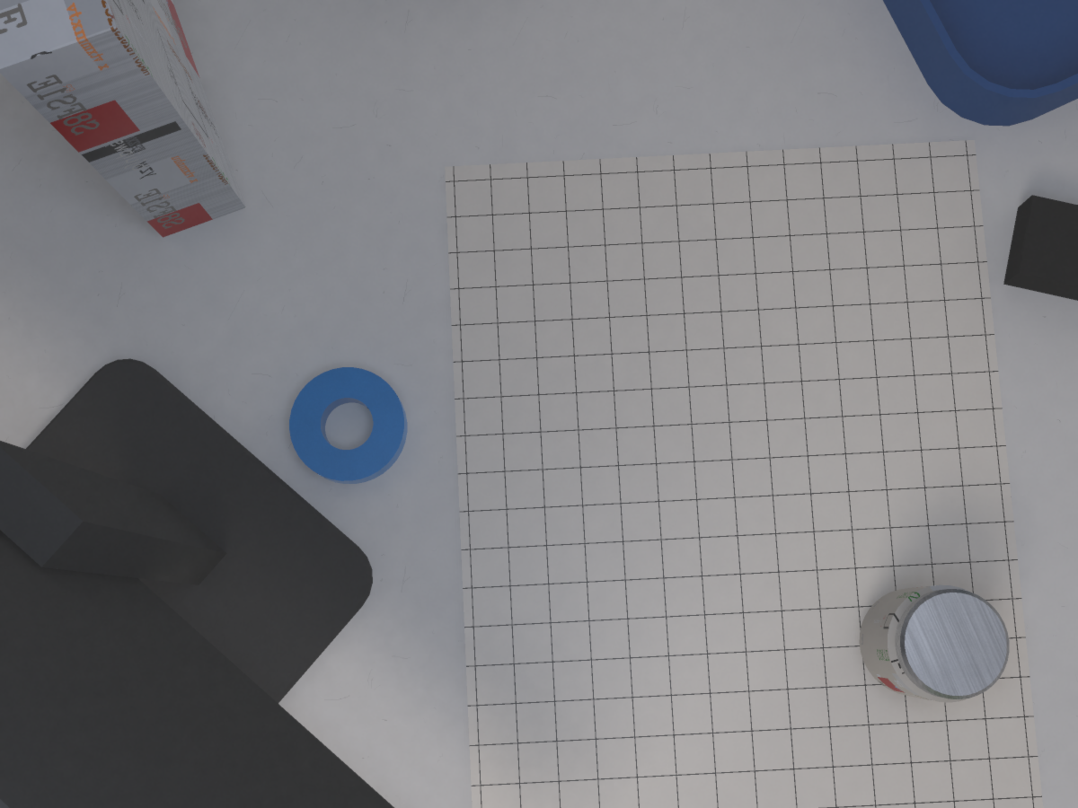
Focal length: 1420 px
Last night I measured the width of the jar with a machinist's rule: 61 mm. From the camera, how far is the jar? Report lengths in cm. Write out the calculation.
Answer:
Real size ≈ 6.1 cm (your figure)
Endpoints: (934, 585), (934, 700)
Size in the image = 700 − 585 = 115 px
Distance = focal length × real size ÷ size in the image = 1420 × 6.1 ÷ 115 = 75.3 cm
